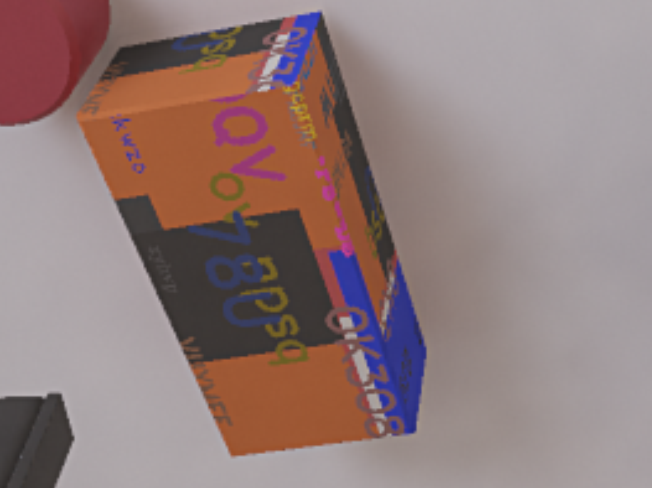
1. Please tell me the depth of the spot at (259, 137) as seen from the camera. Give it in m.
0.214m
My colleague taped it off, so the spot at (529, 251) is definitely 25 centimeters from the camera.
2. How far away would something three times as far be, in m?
0.75m
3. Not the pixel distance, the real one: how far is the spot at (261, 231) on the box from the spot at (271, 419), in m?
0.044m
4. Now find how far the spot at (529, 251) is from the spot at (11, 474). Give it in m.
0.15m
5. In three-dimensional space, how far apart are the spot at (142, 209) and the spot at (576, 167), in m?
0.08m
